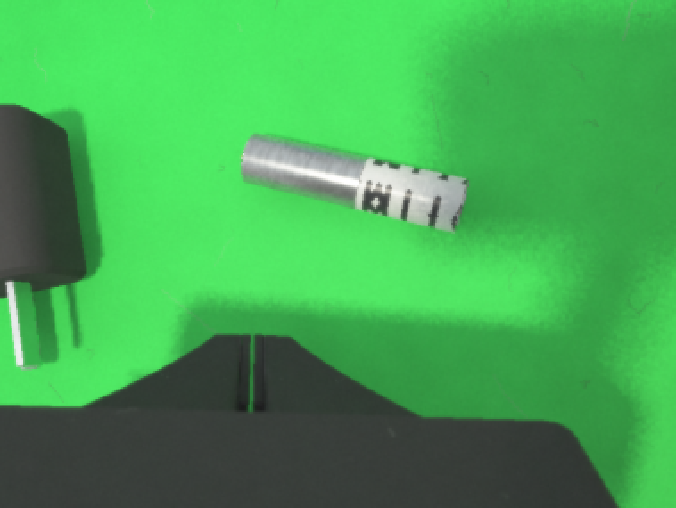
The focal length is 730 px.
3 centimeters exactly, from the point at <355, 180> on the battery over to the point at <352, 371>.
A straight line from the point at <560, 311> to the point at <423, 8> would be 5.2 centimeters long.
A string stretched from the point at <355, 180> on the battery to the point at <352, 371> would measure 3 centimeters.
